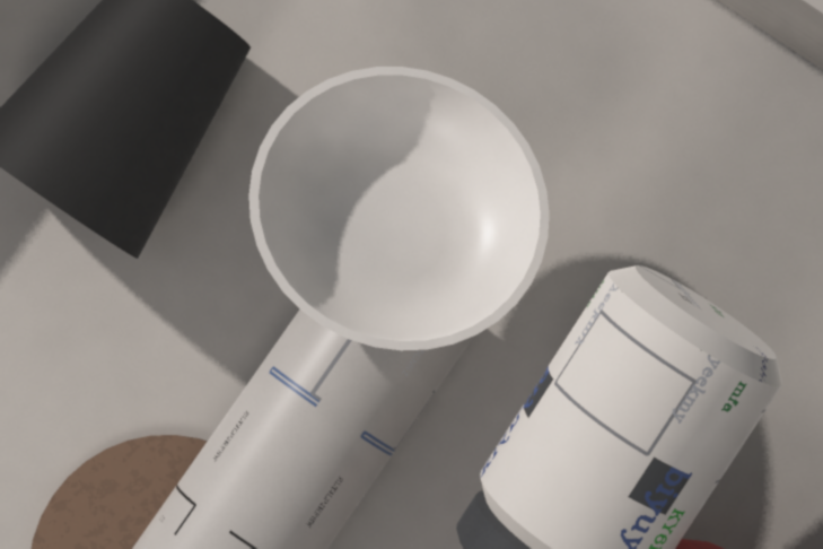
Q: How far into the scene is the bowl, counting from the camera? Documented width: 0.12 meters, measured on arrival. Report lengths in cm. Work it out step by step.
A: Actual size = 12.0 cm (given)
Endpoints: (293, 103), (505, 314)
Size in pixels = sqrt((505 - 293)^2 + (314 - 103)^2) = 299 px
Focal length ≈ 2240 px
Depth = focal length * actual size / size in pixels = 2240 * 12.0 / 299 = 89.9 cm
